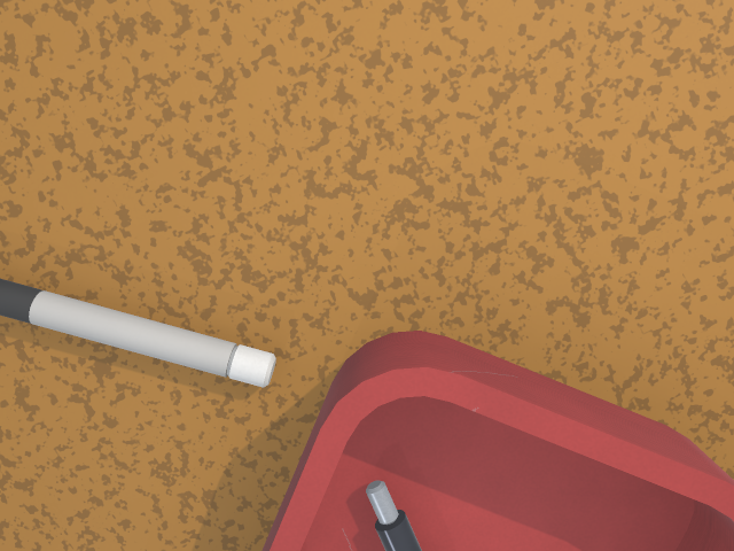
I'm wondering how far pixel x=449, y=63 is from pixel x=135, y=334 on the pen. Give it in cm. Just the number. 10.3
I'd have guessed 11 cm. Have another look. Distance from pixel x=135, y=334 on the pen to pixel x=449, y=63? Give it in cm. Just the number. 10.3
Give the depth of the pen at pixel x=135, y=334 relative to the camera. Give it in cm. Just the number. 15.9
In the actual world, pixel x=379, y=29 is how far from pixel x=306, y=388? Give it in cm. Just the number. 9.4
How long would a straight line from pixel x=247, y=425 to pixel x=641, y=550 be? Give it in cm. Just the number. 11.3
